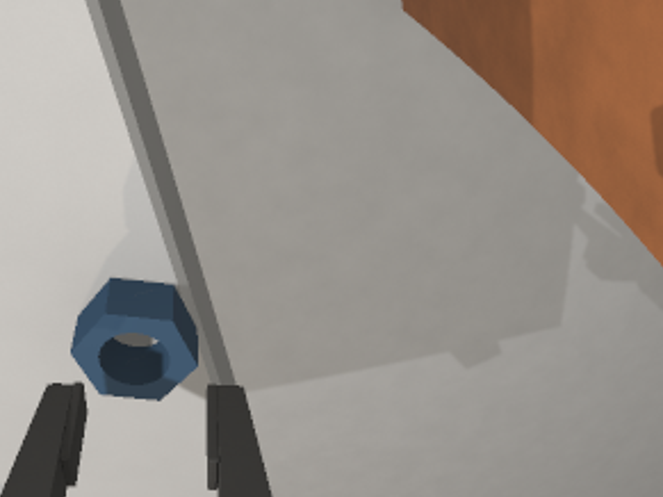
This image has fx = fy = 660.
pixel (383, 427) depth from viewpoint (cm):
144.5
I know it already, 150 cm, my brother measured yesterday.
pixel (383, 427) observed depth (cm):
150
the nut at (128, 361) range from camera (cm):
15.9
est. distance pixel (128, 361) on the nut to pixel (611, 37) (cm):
40.6
